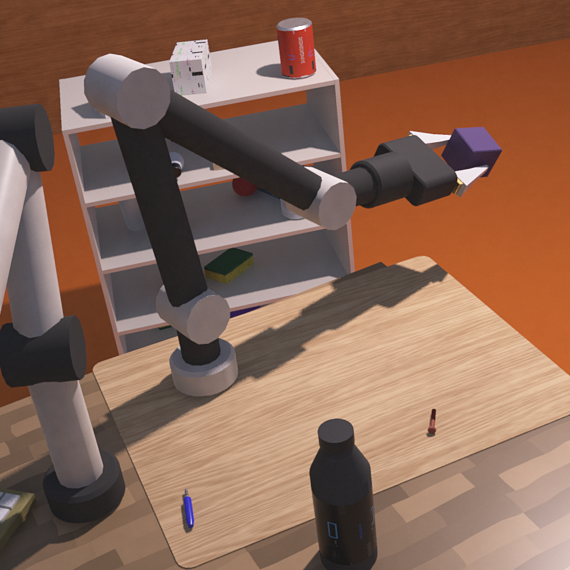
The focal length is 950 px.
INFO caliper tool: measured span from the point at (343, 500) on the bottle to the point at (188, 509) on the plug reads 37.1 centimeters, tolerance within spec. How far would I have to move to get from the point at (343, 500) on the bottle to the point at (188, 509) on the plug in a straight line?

Straight line: 37.1 centimeters.

